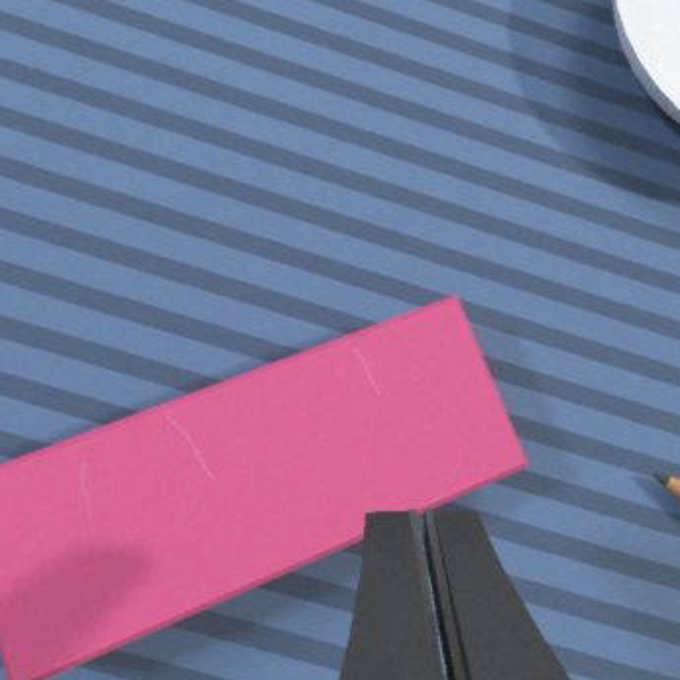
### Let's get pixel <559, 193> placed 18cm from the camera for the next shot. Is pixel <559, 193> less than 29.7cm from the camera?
Yes.

